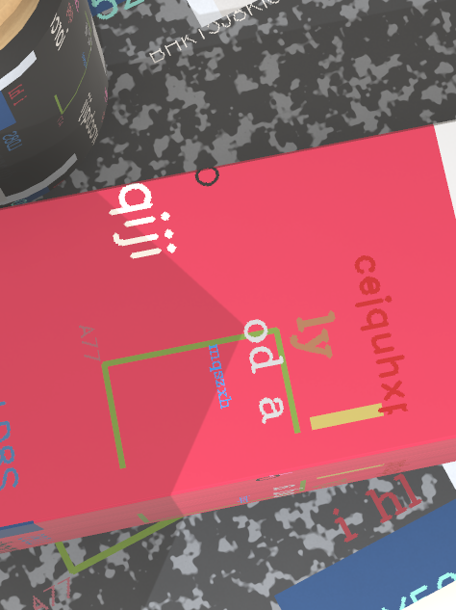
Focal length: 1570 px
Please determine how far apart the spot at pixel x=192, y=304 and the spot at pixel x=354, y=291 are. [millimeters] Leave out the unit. 43
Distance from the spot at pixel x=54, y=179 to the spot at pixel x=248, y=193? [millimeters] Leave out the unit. 80
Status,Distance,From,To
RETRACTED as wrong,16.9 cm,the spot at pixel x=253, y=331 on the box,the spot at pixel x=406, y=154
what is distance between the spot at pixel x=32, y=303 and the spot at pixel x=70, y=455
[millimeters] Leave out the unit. 42
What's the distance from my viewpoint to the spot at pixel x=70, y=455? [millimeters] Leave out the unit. 412
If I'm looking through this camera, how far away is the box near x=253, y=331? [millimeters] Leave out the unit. 417
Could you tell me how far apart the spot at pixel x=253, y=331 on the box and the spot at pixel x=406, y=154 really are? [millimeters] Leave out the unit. 64
